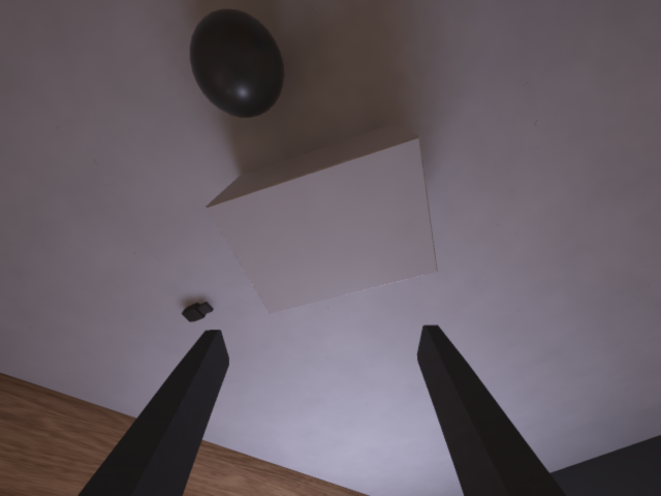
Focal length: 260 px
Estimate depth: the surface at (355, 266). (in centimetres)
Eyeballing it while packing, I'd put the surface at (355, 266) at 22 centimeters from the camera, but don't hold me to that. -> Close to 17.8 centimeters.
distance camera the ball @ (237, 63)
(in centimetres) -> 13.5 centimeters, roughly.
